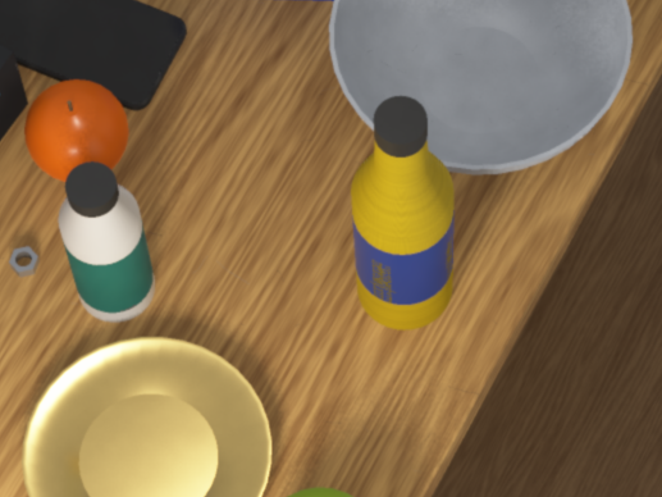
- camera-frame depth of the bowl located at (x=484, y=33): 1.87 m
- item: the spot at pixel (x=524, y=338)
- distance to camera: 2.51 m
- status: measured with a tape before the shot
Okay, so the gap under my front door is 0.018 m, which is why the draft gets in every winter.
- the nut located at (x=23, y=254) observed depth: 1.82 m
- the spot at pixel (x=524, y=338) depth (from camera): 2.51 m
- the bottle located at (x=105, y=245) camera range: 1.71 m
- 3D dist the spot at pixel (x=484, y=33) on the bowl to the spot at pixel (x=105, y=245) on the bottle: 0.32 m
